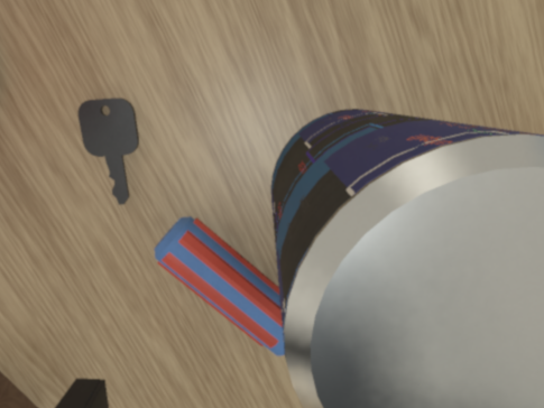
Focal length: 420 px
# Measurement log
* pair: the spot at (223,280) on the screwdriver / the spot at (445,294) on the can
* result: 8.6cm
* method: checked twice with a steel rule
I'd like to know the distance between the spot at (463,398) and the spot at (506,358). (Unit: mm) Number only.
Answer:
7
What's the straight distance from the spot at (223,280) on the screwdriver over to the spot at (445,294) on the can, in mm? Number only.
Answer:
86
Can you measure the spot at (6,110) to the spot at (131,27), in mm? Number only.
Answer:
48
